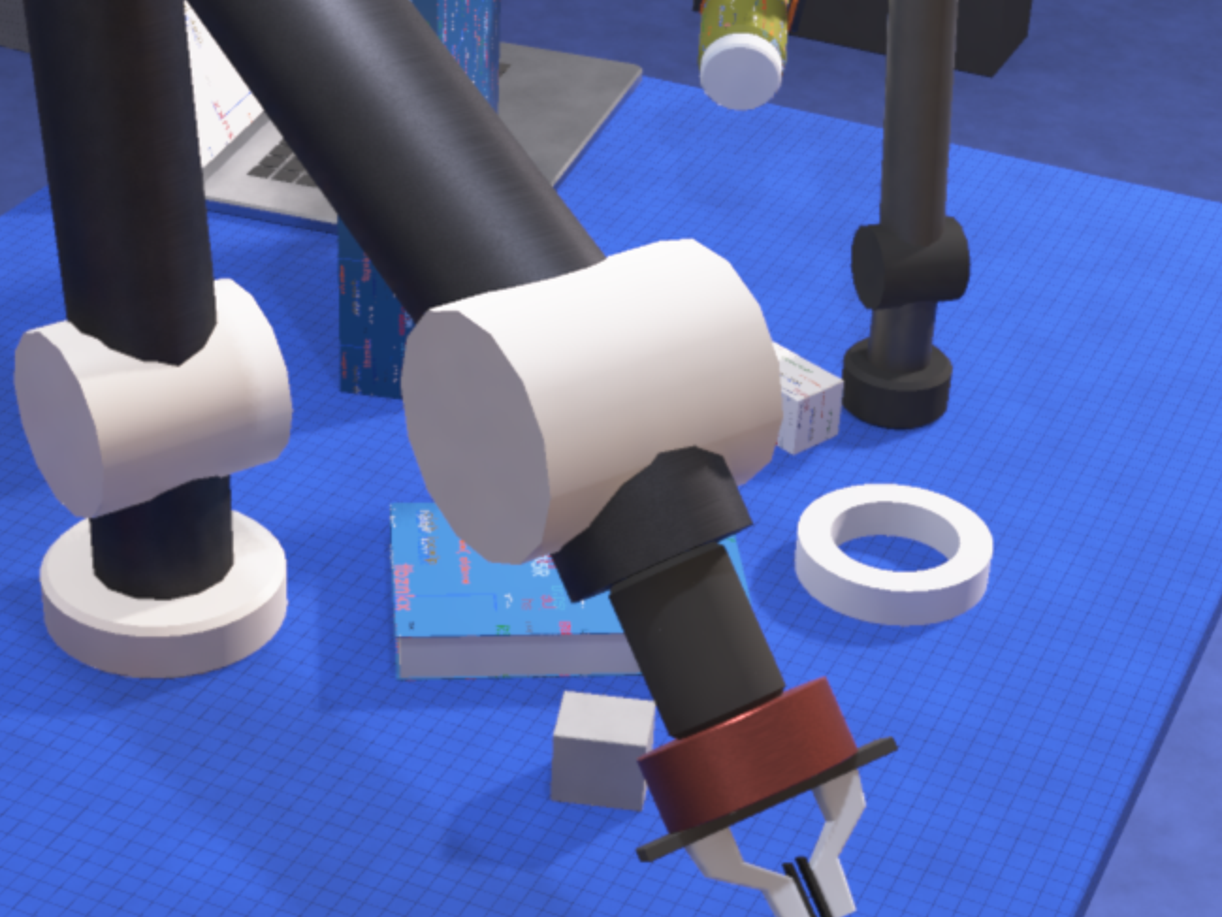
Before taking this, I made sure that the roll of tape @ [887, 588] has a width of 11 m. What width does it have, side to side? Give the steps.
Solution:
11 m can't be right, so I'll go by the picture.
Depth ~ 151.5 cm
Endpoints: (796, 545), (989, 564)
Size in the image = sqrt((989 - 796)**2 + (564 - 545)**2) = 194 px
Focal length ~ 2640 px
Actual size = depth * size in the image / focal length = 151.5 * 194 / 2640 = 11.1 cm
